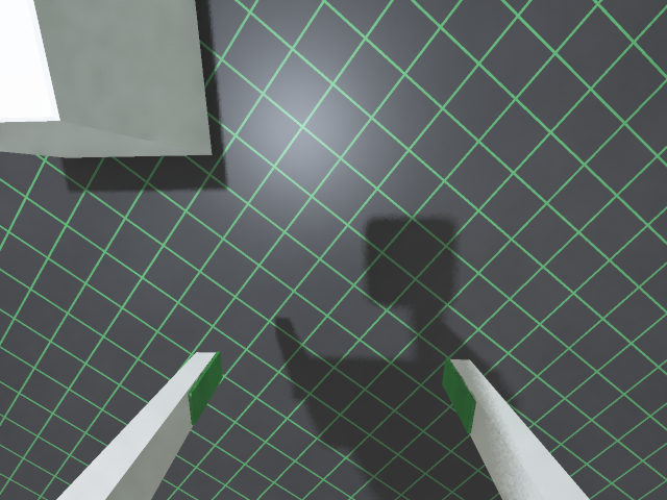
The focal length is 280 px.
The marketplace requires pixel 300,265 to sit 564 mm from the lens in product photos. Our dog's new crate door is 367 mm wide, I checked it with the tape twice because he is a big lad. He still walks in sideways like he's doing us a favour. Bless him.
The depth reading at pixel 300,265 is 166 mm.
